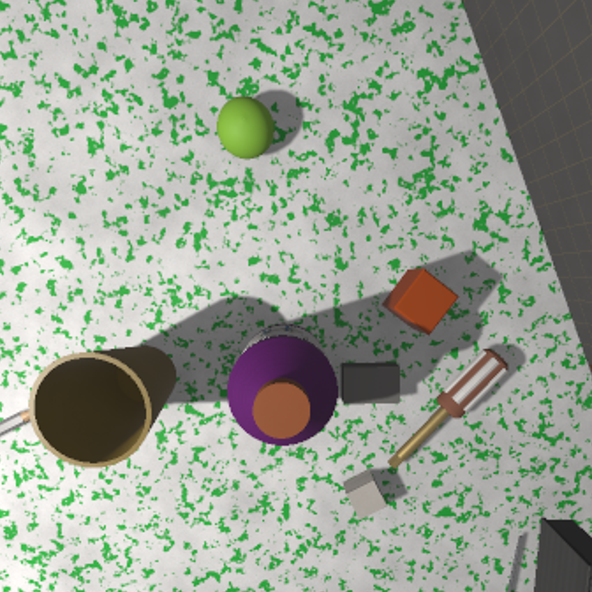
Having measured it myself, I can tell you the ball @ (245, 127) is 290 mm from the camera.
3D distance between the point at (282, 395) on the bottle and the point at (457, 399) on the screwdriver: 148 mm.
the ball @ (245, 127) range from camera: 290 mm.
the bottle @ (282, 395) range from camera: 209 mm.
